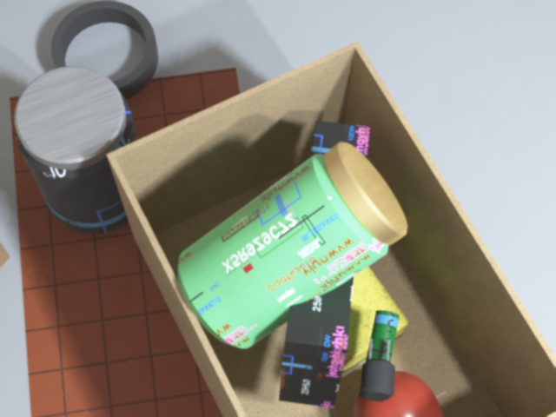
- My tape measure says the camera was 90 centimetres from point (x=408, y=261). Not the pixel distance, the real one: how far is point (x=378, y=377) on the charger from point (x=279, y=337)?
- 13.9 centimetres
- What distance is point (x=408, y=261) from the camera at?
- 90 centimetres
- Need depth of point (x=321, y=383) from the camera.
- 73.3 centimetres
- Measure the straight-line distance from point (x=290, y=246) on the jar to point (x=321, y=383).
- 11.2 centimetres
